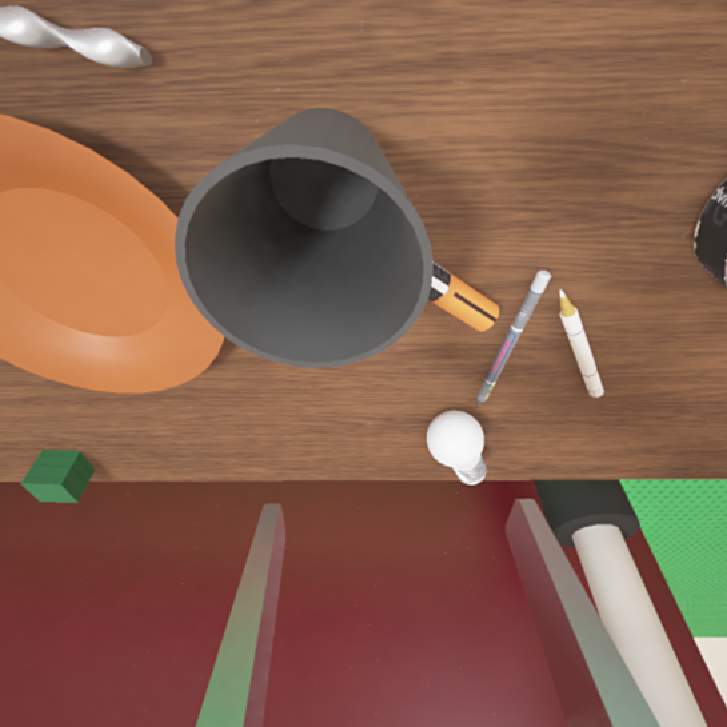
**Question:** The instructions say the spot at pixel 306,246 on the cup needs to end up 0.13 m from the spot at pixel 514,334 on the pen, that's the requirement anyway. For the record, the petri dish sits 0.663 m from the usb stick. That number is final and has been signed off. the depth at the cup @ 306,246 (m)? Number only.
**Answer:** 0.197

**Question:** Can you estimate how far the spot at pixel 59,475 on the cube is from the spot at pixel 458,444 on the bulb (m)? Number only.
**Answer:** 0.338

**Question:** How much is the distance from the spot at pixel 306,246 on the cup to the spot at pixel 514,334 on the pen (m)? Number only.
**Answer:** 0.141

